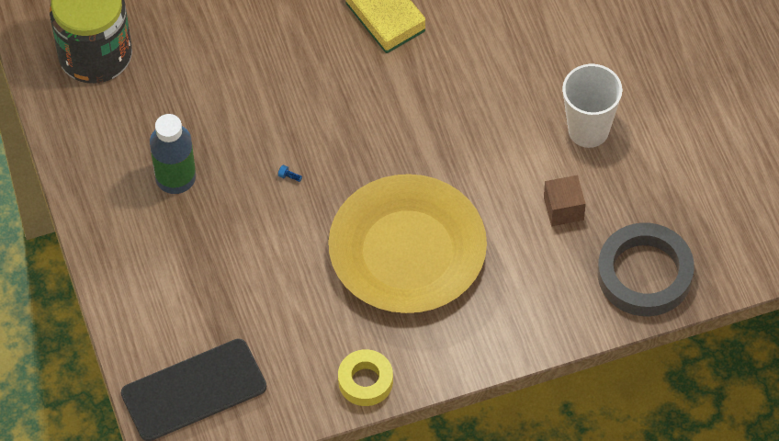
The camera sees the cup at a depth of 361 cm.
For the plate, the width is 18 cm.
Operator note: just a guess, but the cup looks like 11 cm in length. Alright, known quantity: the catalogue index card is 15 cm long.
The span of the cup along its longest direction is 10 cm.
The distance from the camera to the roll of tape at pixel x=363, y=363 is 345 cm.
